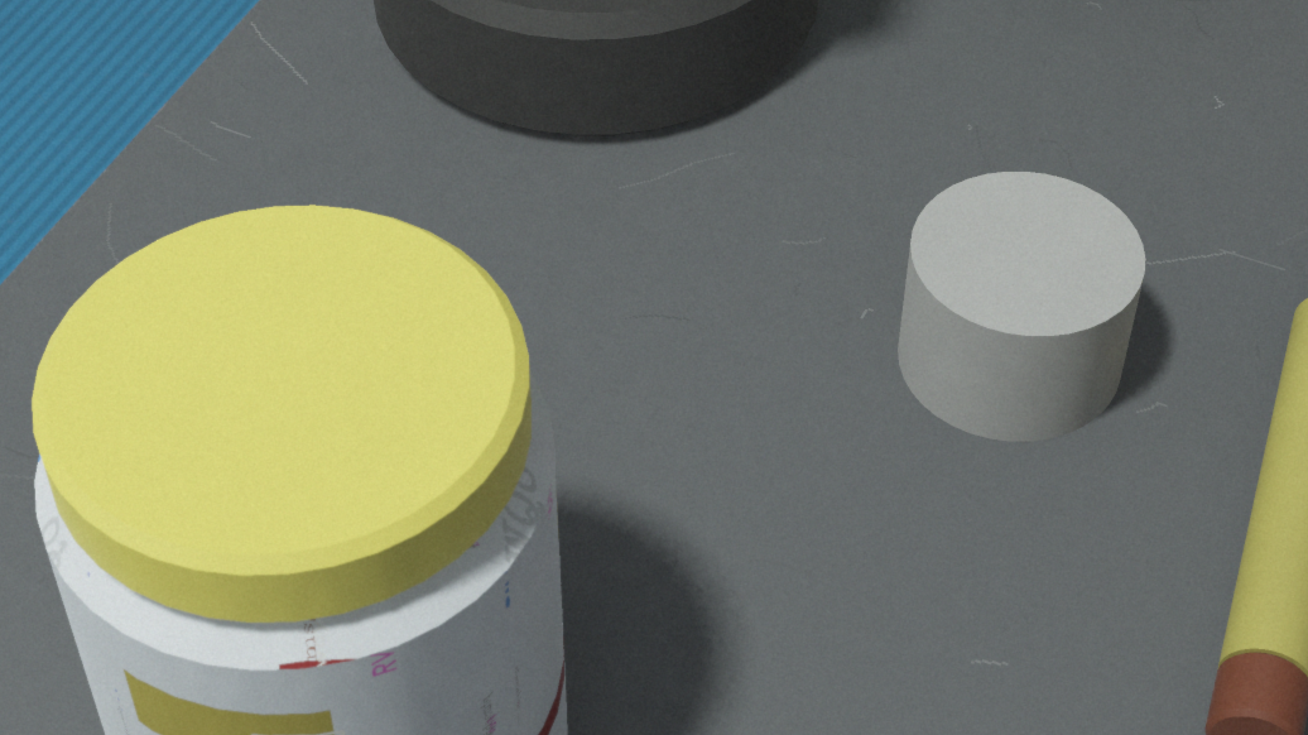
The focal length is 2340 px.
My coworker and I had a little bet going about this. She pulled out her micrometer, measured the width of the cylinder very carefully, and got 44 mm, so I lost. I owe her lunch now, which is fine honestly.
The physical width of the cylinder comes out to 44 mm.
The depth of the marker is 430 mm.
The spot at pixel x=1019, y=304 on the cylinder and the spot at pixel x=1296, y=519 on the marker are 65 mm apart.
